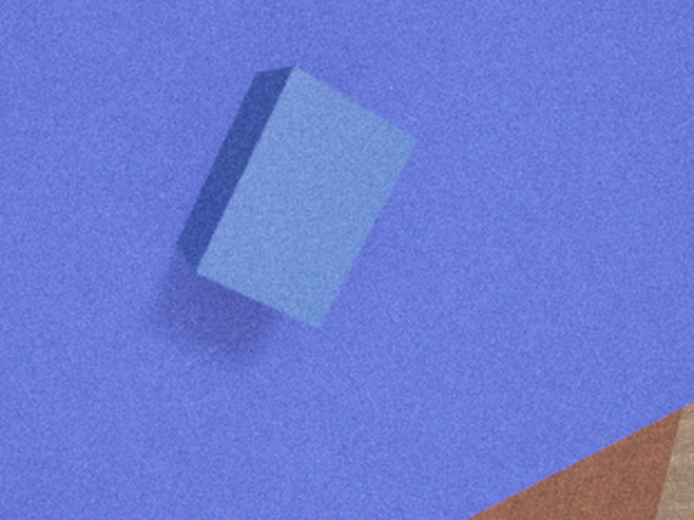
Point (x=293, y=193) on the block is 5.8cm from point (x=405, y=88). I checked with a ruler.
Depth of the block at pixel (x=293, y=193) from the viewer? Approx. 16.1cm
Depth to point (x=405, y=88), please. Approx. 20.3cm
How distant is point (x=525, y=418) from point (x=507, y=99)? Approx. 10cm
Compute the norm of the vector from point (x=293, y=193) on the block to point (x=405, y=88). 5.8cm
